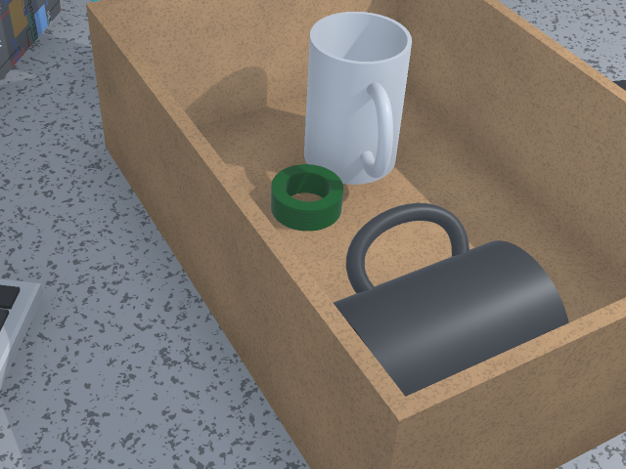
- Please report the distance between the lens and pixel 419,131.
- Approx. 707 millimeters.
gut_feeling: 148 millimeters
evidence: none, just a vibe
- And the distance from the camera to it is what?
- Approx. 707 millimeters.
